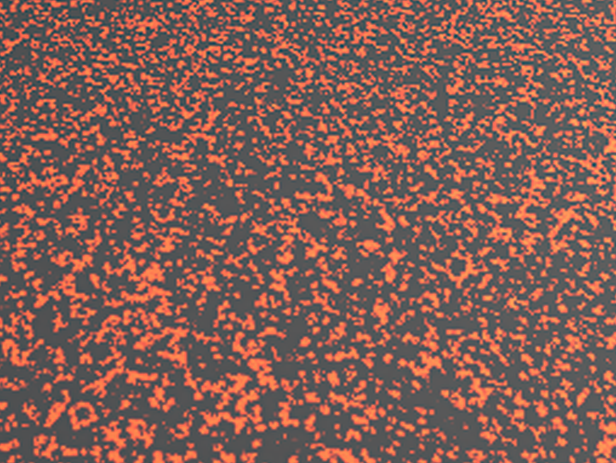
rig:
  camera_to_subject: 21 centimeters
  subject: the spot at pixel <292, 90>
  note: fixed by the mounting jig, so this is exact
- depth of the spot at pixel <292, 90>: 21 centimeters
